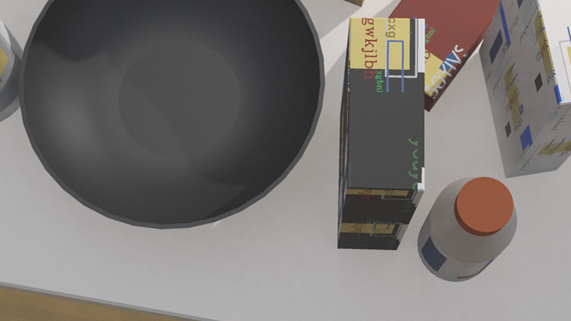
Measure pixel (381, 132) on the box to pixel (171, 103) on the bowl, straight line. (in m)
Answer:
0.224
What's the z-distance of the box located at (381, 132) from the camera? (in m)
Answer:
0.549
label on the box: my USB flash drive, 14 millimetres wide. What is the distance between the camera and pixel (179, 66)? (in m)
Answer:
0.741
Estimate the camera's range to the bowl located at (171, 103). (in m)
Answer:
0.735
